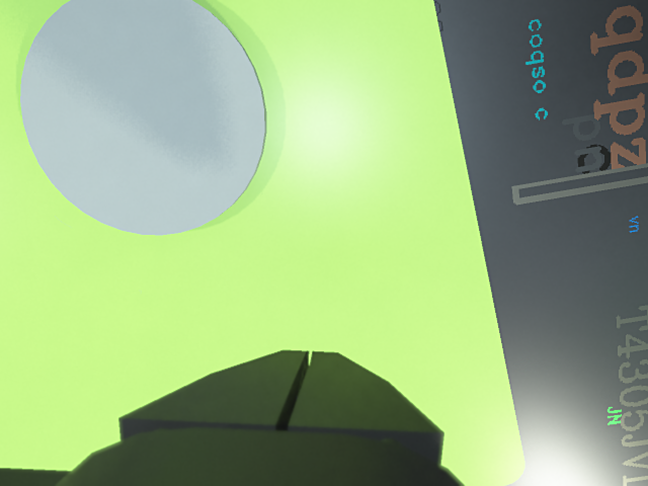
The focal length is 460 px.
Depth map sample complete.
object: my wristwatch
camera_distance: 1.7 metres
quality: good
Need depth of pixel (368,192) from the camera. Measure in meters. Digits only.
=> 0.172
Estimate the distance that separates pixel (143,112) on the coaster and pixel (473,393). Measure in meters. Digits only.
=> 0.167
